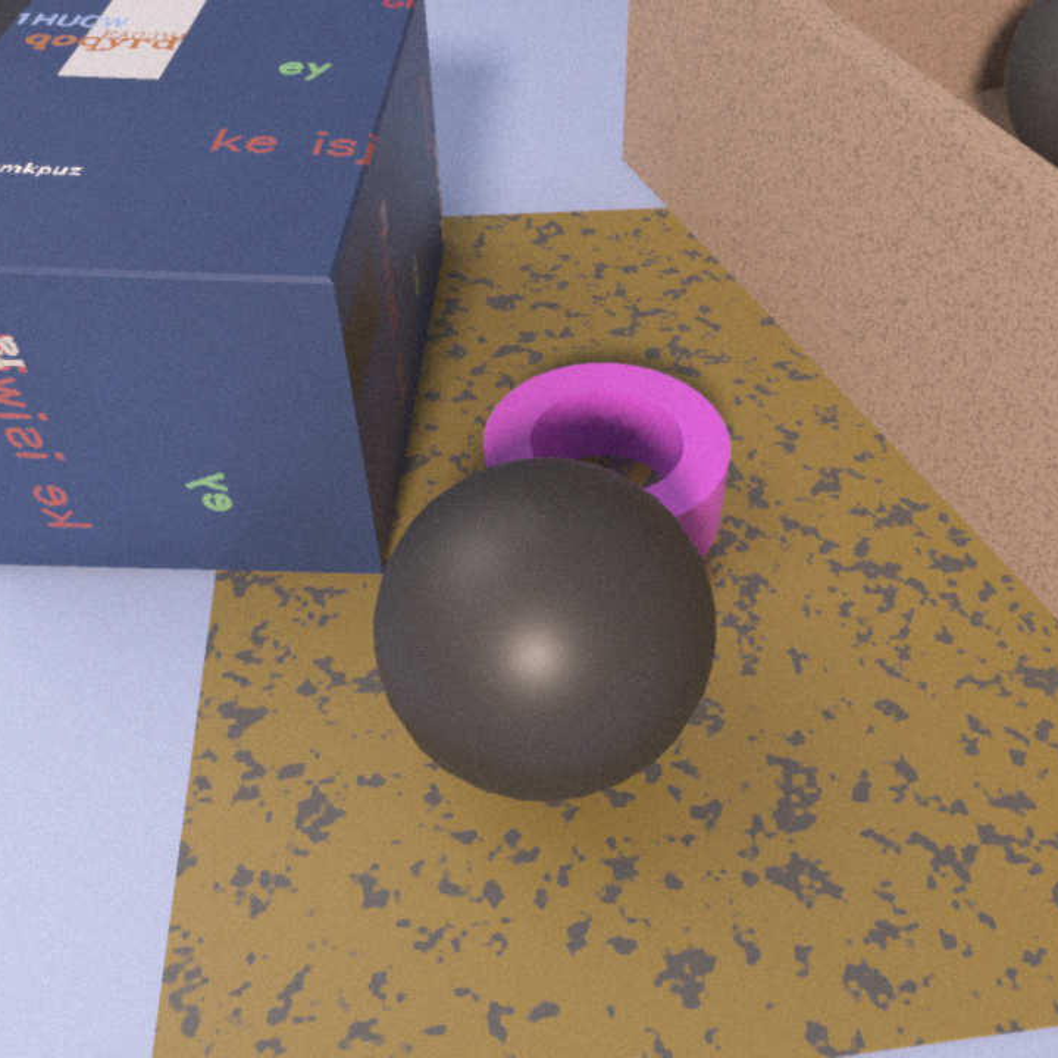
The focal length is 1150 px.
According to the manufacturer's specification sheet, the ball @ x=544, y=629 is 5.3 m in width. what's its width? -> Roughly 5.3 cm. The 5.3 m figure must have the wrong number or unit.
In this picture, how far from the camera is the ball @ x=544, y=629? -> 16.5 cm
